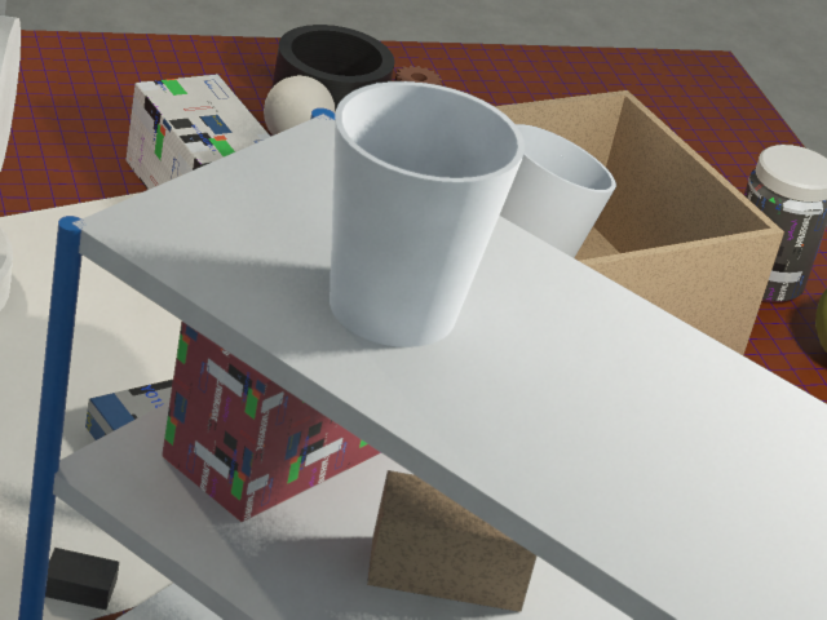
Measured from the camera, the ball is 166cm away.
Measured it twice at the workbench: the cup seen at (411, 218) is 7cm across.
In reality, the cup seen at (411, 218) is 7cm wide.
